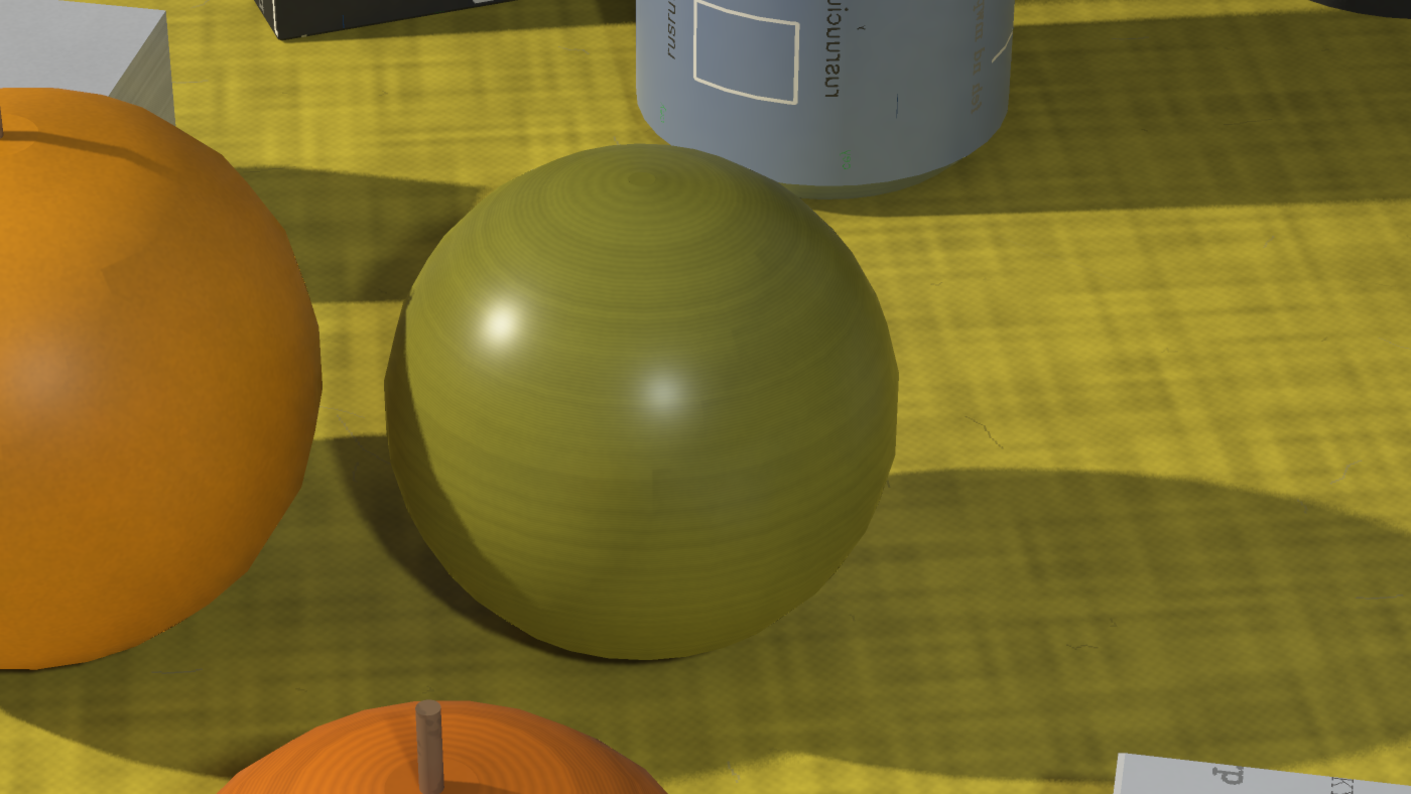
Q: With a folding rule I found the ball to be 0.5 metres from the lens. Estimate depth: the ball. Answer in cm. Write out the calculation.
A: Distance ≈ 50.0 cm (as stated)
No estimate is needed, so the answer is 50.0 cm.
